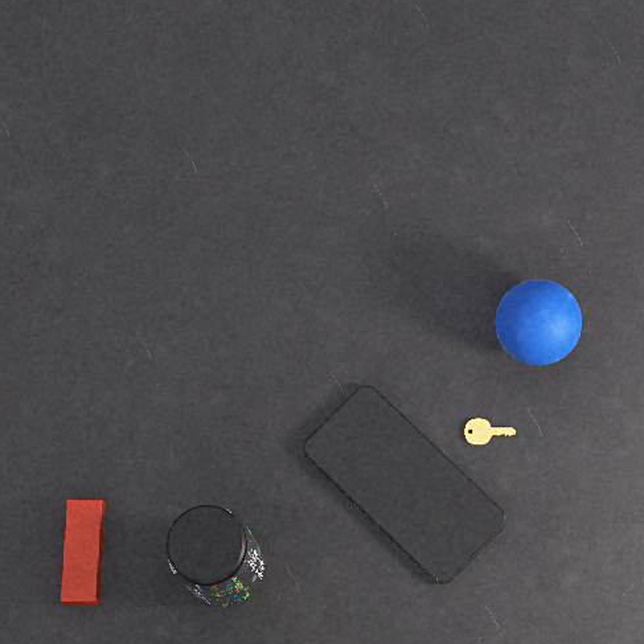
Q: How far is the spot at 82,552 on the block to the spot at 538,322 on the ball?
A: 1.3 feet
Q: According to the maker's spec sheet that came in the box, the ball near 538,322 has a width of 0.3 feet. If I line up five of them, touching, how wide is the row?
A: 1.5 feet
